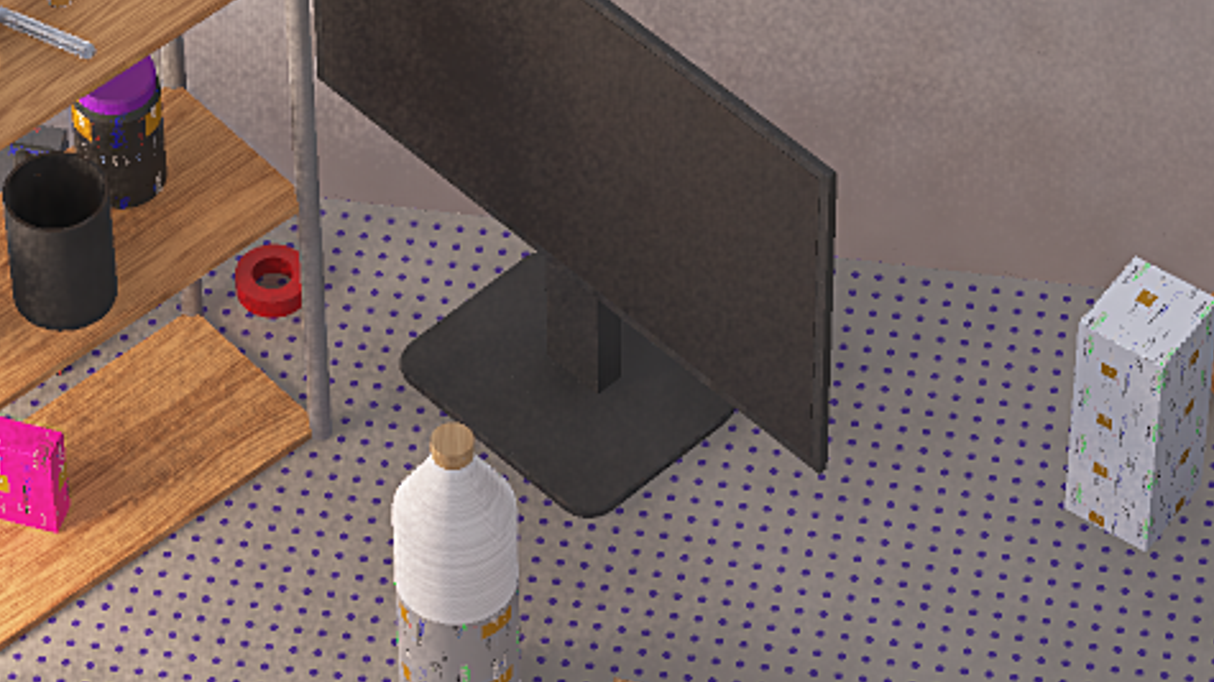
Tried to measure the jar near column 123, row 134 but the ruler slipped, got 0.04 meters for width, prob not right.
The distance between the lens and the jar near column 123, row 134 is 4.89 meters.
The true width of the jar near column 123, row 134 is 0.06 meters.
